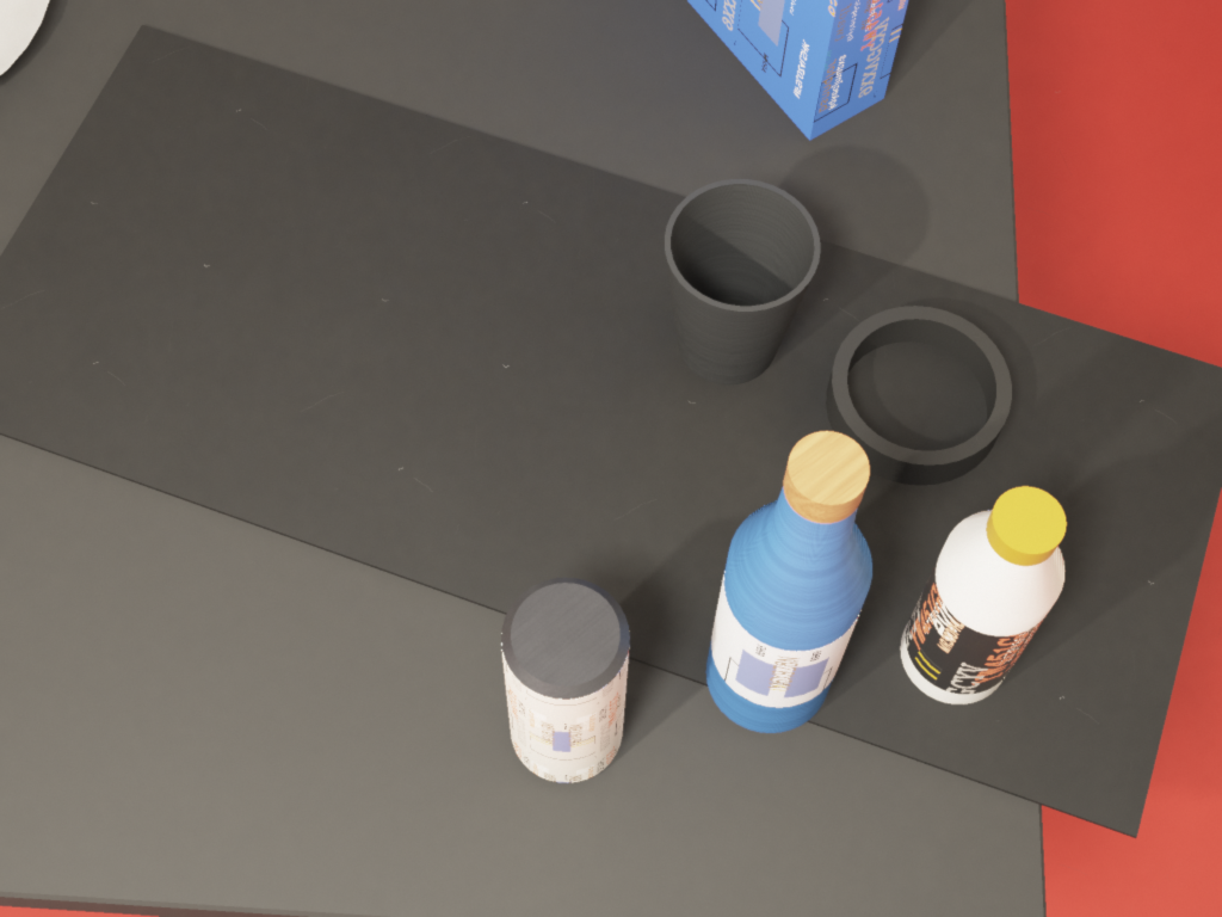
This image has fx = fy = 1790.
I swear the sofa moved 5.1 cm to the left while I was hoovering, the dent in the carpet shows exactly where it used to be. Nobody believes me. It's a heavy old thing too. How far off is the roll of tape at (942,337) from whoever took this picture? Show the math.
Real span ≈ 9.1 cm
Edge pixels: (834, 359), (1001, 431)
Span in the image = √((1001 - 834)² + (431 - 359)²) = 182 px
Depth = focal length × real span / span in the image = 1790 × 9.1 / 182 = 89.5 cm
